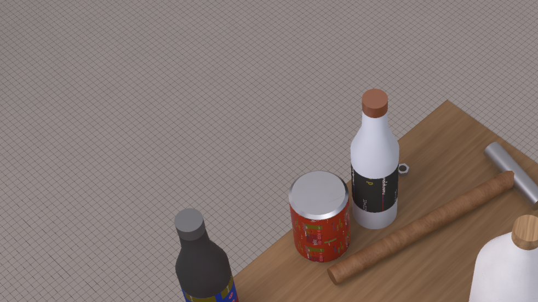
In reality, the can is 7.2 cm wide.
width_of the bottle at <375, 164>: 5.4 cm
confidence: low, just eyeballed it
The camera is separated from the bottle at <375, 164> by 114.5 cm.
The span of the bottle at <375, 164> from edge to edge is 5.8 cm.
